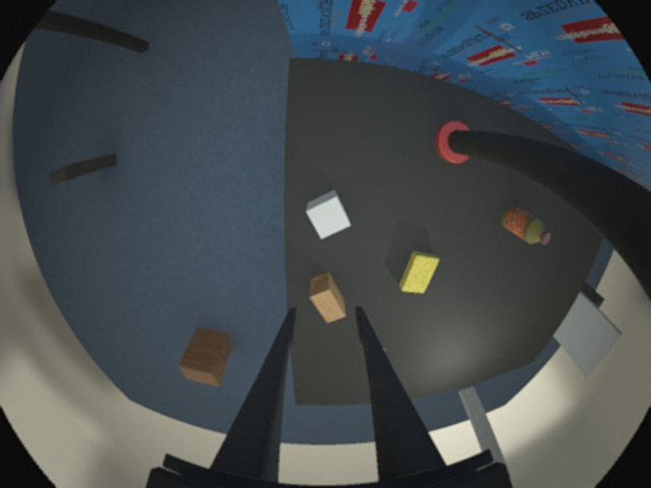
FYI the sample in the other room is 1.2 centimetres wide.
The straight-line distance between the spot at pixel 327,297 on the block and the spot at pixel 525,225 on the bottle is 50 centimetres.
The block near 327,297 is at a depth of 47 centimetres.
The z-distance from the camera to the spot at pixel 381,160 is 41 centimetres.
